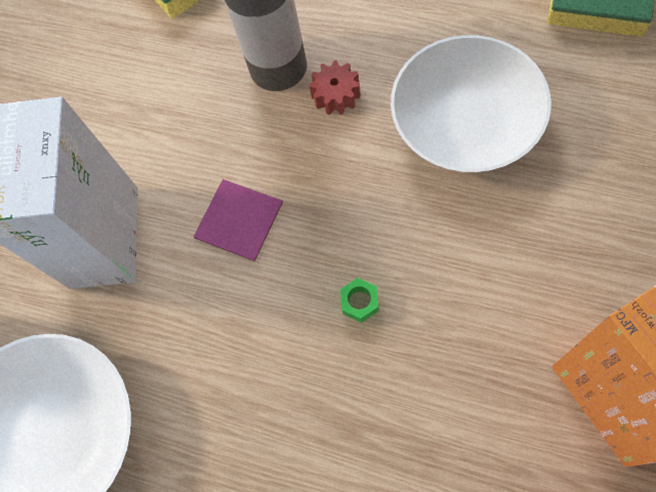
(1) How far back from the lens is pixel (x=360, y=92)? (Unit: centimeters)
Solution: 68.4 centimetres
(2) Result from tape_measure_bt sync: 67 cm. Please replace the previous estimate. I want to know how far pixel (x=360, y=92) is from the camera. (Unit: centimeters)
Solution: 67 centimetres
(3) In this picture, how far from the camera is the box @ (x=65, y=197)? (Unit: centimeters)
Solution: 50.1 centimetres
